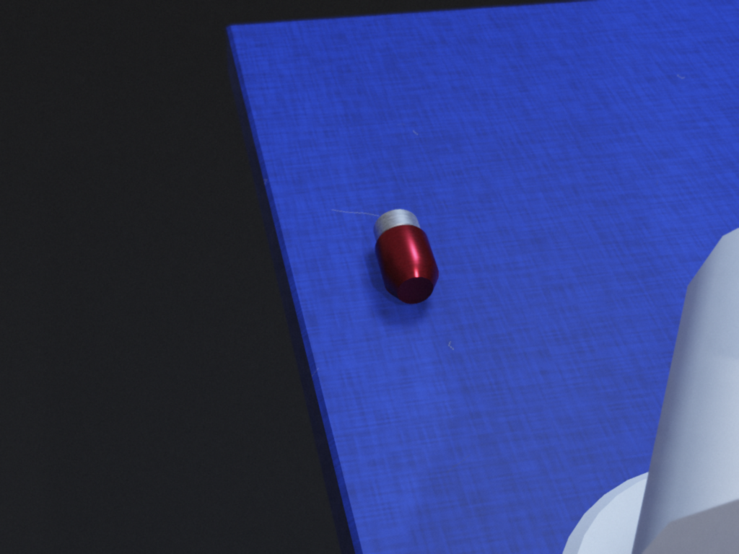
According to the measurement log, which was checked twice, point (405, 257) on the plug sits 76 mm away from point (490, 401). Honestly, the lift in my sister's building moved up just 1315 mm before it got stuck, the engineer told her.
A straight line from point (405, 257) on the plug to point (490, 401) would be 76 mm long.
